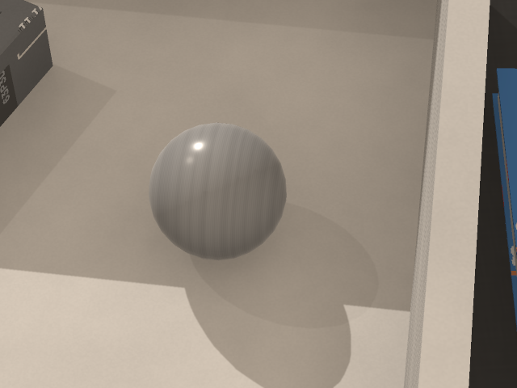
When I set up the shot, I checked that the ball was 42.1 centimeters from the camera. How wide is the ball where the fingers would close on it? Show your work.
Depth ~ 42.1 cm (as stated)
Edges: (149, 191), (286, 191)
Size in the image = 286 - 149 = 137 px
Focal length ~ 1480 px
Physical size = depth * size in the image / focal length = 42.1 * 137 / 1480 = 3.9 cm
